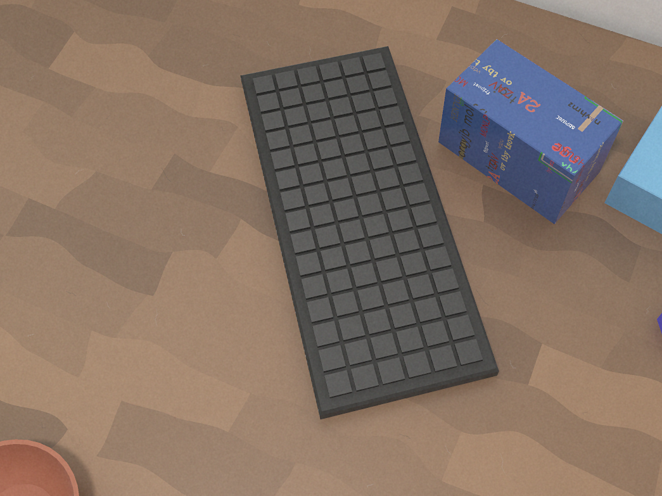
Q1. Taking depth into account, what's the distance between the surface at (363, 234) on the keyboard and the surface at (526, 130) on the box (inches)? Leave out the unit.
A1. 5.7

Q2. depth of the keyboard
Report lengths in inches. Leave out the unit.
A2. 26.4

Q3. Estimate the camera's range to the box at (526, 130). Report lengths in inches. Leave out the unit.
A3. 25.5

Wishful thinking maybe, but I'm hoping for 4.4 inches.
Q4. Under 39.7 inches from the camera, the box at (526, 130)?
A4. Yes

